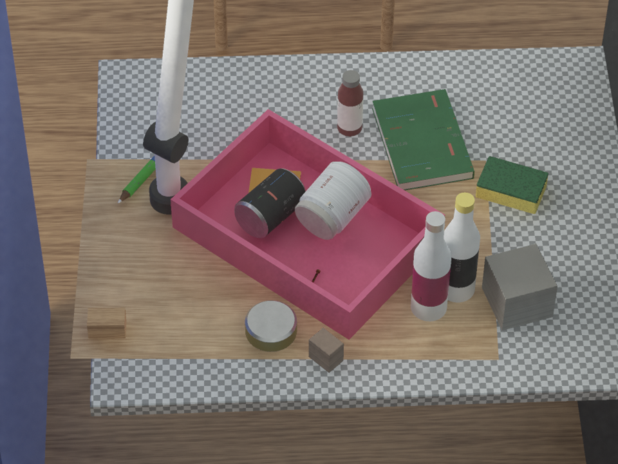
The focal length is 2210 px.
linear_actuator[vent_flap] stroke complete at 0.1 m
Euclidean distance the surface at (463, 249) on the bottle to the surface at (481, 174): 0.3 m.
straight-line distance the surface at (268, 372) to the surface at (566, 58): 0.9 m.
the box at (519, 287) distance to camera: 3.6 m.
